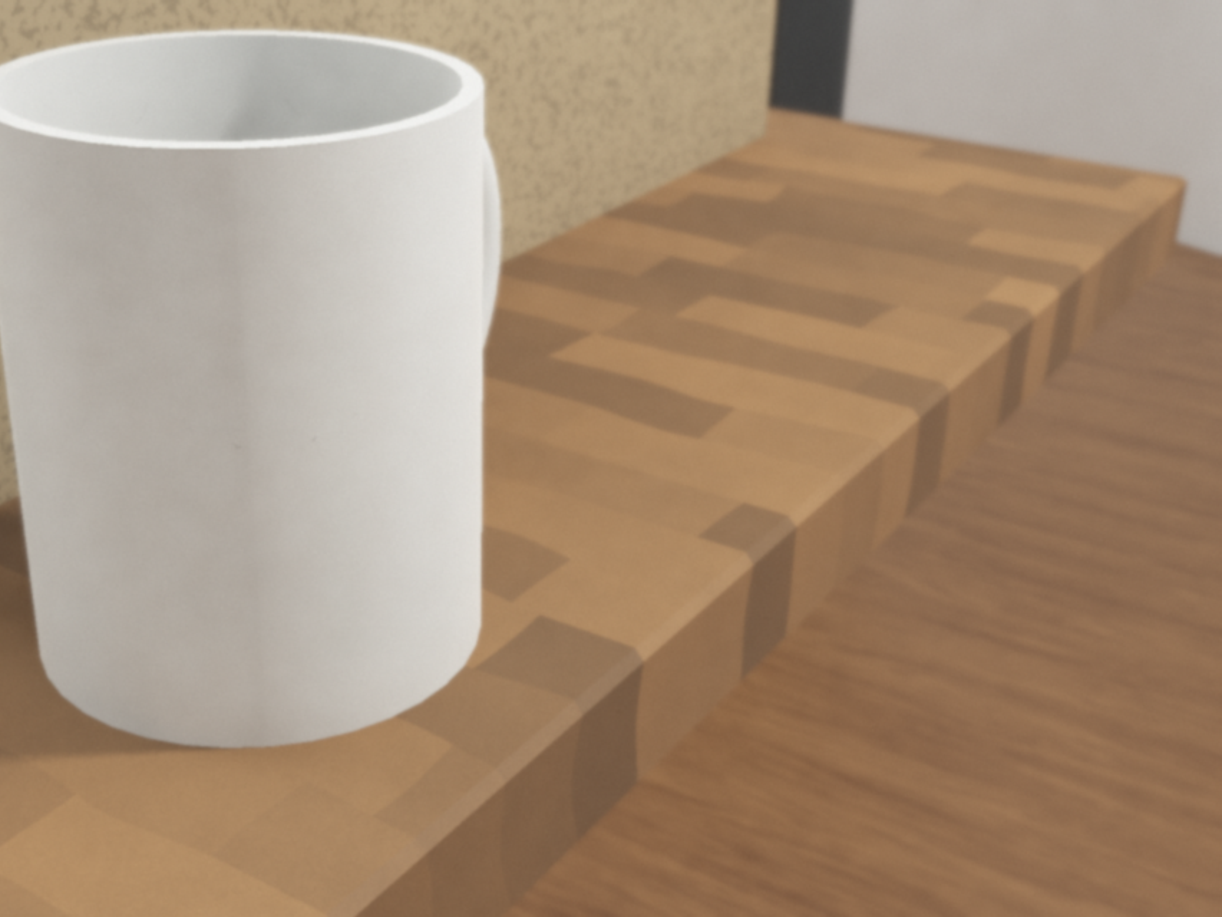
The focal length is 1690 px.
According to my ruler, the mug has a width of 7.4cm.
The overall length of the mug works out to 12.2cm.
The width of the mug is 7.4cm.
